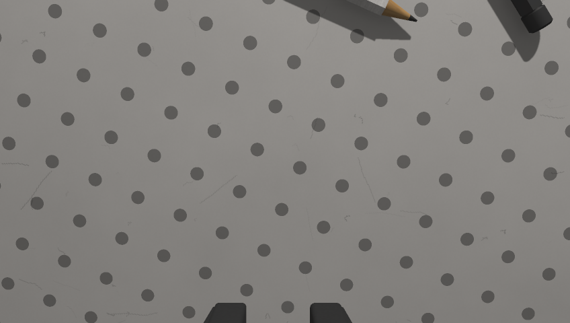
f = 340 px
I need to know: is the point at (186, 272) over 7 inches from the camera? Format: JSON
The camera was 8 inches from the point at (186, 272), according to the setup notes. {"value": true}
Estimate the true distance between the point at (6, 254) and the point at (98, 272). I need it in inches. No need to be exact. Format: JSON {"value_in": 2}
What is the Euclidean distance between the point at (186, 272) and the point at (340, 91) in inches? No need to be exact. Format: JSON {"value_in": 5}
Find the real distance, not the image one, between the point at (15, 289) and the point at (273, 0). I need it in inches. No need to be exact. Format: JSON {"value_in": 9}
